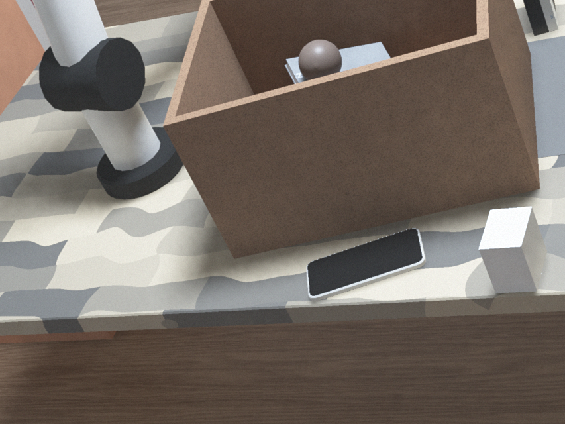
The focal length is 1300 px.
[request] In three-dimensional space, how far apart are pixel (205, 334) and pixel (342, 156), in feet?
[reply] Approximately 3.7 feet
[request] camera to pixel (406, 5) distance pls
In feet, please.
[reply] Approximately 5.7 feet
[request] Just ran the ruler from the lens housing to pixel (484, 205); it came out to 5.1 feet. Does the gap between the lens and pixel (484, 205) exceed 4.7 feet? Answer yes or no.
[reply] Yes
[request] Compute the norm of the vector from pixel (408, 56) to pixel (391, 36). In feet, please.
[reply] Approximately 1 foot
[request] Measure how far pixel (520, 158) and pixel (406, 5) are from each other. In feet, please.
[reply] Approximately 1.1 feet
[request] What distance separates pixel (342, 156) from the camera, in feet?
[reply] Approximately 5 feet
